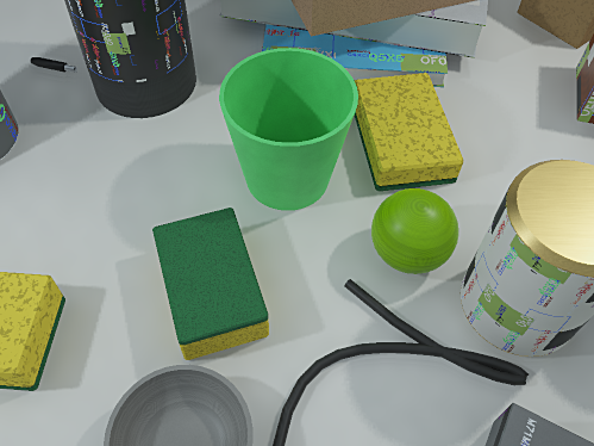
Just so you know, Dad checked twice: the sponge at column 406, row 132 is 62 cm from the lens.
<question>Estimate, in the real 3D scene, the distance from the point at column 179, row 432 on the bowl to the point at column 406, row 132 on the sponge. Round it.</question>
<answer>~36 cm</answer>
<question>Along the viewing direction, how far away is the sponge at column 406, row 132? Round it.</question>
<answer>62 cm</answer>
